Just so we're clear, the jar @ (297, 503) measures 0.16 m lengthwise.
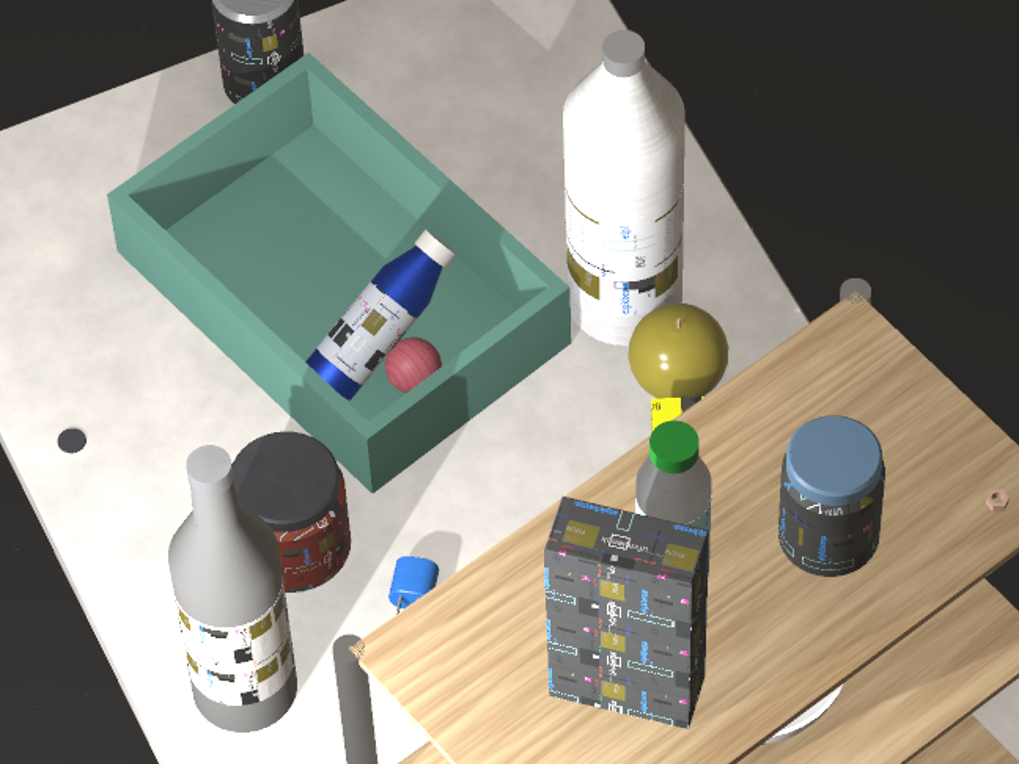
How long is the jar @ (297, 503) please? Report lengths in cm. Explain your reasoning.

True span = 16.0 cm (given)
Answer: 16.0 cm
